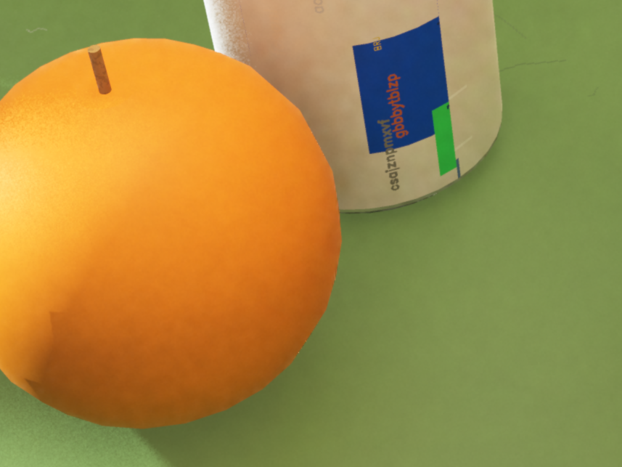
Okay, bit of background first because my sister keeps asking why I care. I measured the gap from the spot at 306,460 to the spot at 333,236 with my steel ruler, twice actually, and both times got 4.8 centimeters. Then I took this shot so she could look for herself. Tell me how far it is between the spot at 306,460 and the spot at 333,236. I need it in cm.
4.8 centimeters.
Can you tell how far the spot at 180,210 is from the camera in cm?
35 centimeters.
